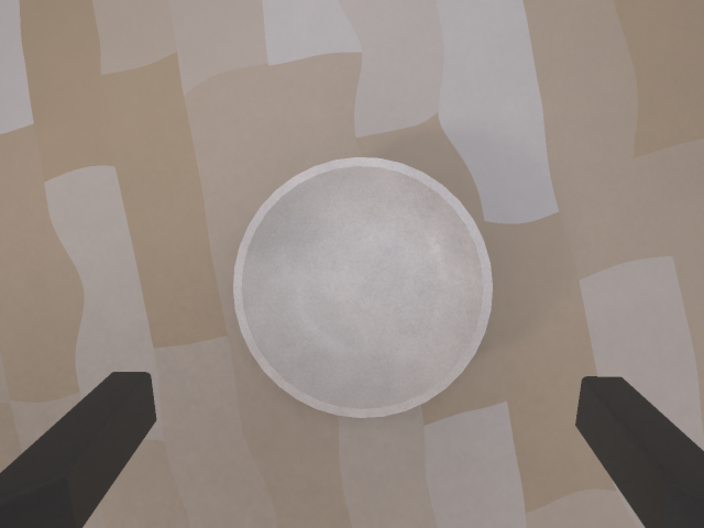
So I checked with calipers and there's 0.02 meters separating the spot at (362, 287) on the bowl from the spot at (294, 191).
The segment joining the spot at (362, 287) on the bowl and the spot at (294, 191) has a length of 0.02 meters.
